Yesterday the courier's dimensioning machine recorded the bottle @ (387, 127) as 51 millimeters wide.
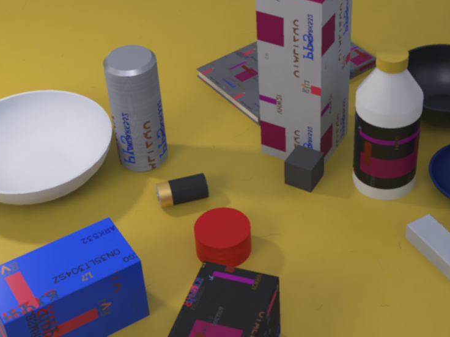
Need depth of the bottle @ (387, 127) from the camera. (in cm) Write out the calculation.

Physical span ≈ 5.1 cm (from the question)
Endpoints: (354, 120), (420, 123)
Apparent span = √((420 − 354)² + (123 − 120)²) = 66 px
Focal length ≈ 920 px
Distance = focal length × physical span / apparent span = 920 × 5.1 / 66 = 71.1 cm
